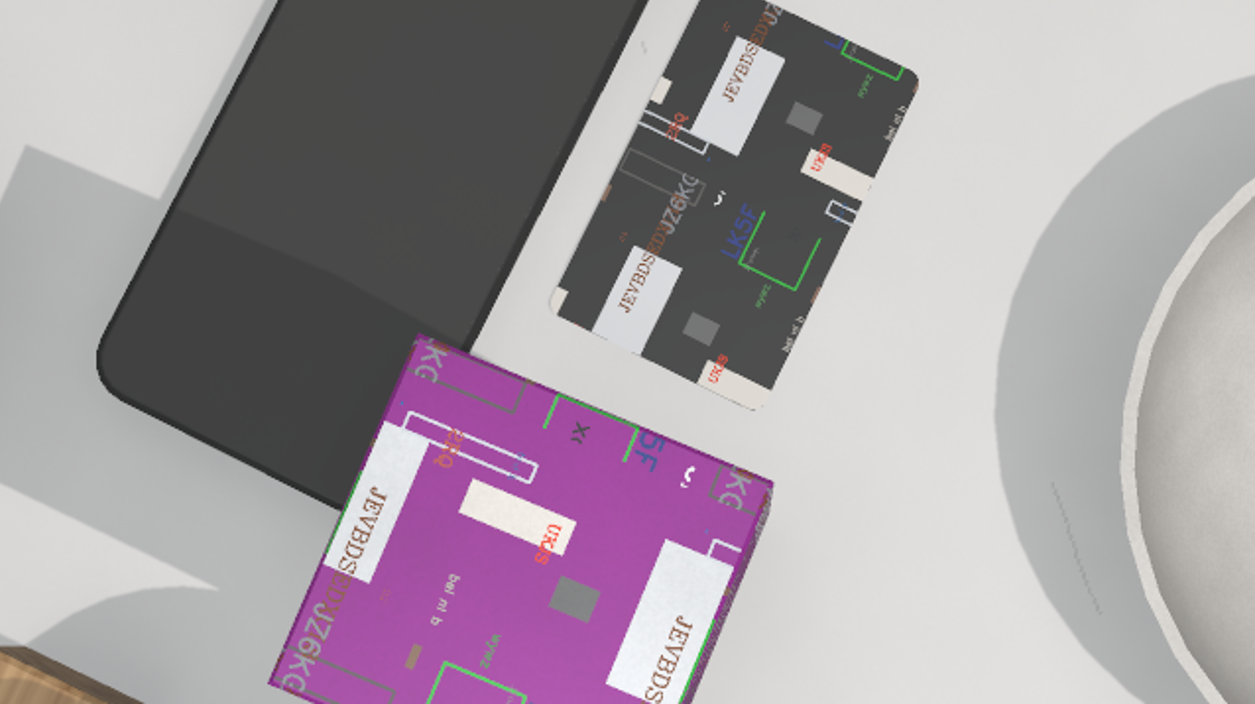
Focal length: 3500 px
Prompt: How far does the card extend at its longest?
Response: About 8.5 centimeters.

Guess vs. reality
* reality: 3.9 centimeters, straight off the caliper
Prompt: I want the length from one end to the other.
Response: 3.9 centimeters end to end.

